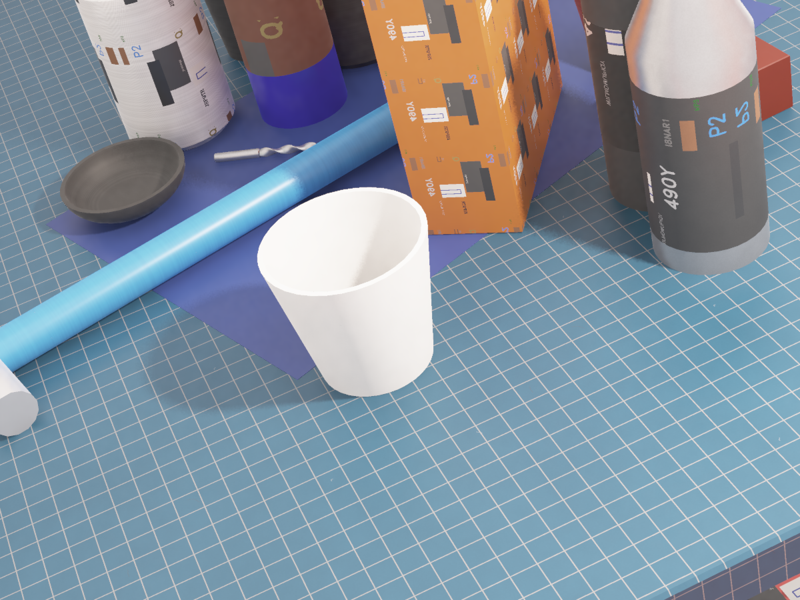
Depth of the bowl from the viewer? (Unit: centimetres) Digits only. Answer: 95.5
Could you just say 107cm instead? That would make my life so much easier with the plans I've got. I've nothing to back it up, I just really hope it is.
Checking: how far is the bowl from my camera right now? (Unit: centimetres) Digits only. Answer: 95.5
